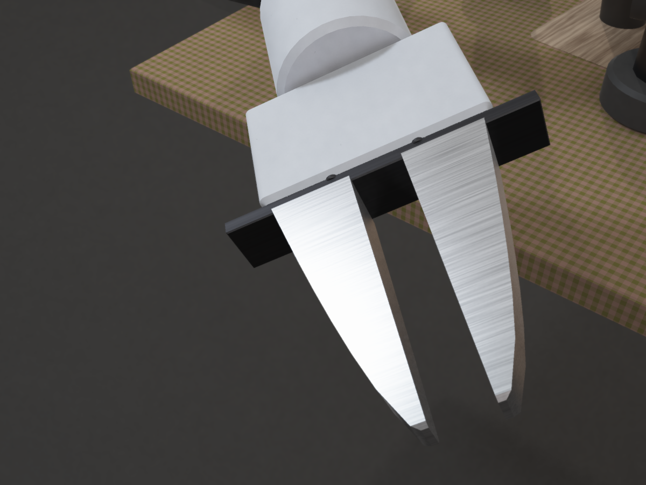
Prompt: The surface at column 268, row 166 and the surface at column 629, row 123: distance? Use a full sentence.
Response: Taking depth into account, the surface at column 268, row 166 and the surface at column 629, row 123 are 44.2 cm apart.

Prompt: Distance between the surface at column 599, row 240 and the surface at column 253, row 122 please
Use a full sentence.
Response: Between the surface at column 599, row 240 and the surface at column 253, row 122, the distance is 32.1 cm.

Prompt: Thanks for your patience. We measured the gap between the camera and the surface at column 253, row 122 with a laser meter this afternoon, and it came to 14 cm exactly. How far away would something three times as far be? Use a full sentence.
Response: That comes to 42 cm.

